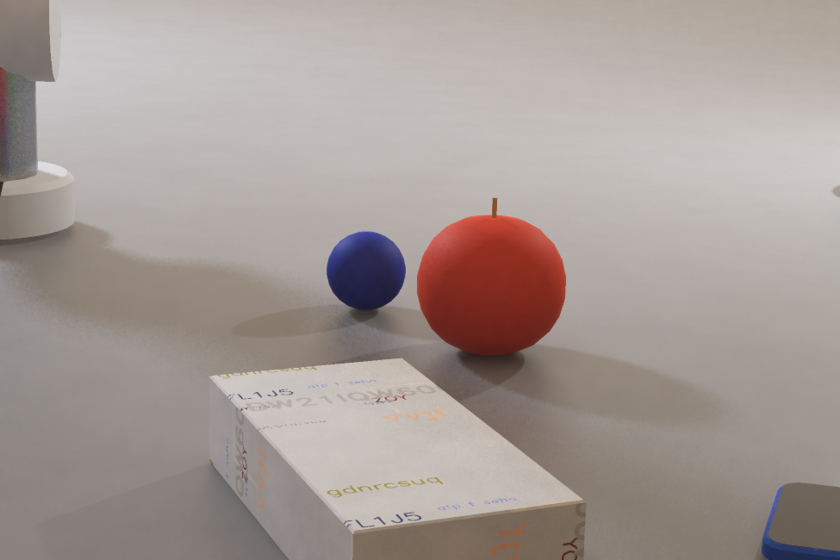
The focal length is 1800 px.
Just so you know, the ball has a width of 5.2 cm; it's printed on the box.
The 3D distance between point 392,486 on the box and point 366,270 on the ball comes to 43.4 cm.
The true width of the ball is 5.2 cm.
